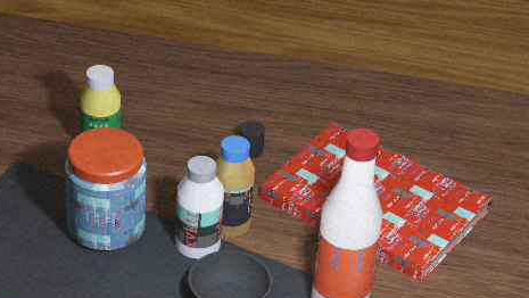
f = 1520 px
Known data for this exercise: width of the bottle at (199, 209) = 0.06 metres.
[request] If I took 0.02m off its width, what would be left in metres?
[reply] 0.04m.
